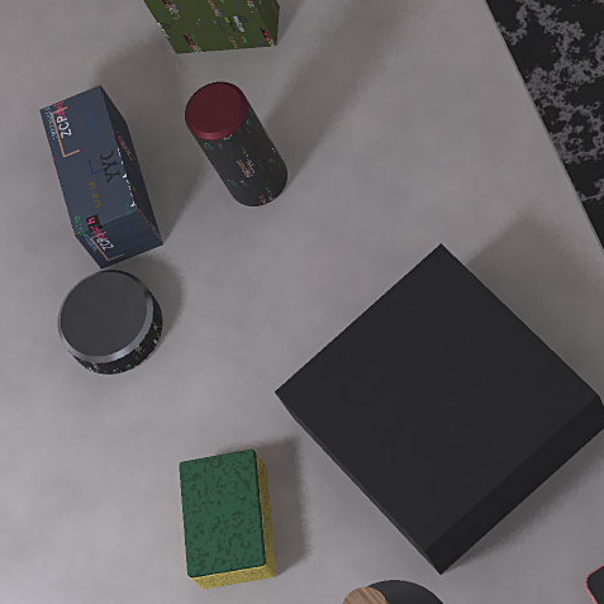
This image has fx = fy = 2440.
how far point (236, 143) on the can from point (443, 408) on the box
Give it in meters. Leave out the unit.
0.28
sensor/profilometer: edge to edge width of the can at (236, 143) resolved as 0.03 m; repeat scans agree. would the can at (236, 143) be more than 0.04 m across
no
